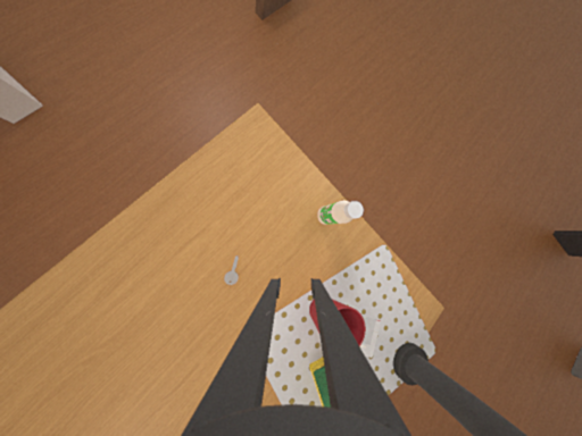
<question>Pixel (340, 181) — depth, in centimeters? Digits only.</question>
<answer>135.5</answer>
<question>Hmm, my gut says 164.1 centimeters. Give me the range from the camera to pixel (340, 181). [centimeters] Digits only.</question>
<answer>135.5</answer>
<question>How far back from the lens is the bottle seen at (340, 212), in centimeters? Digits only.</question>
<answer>37.1</answer>
